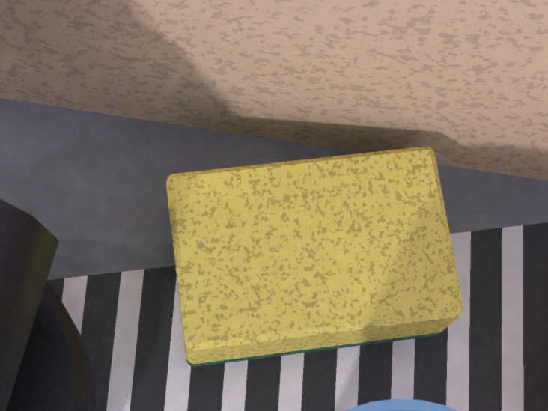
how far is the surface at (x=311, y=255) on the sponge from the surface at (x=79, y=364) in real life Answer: 87 millimeters.
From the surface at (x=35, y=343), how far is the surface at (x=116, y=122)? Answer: 102 millimeters.
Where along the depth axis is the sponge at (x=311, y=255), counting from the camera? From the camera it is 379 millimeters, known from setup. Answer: 379 millimeters.
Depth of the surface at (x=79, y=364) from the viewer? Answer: 370 millimeters.
